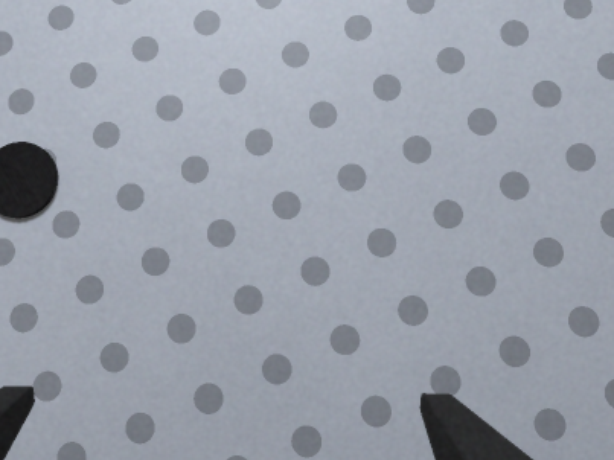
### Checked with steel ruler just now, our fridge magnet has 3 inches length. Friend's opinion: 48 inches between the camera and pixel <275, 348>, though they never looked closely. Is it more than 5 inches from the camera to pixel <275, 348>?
Yep

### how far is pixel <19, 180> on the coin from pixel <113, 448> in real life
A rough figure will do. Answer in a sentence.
Taking depth into account, pixel <19, 180> on the coin and pixel <113, 448> are 4 inches apart.

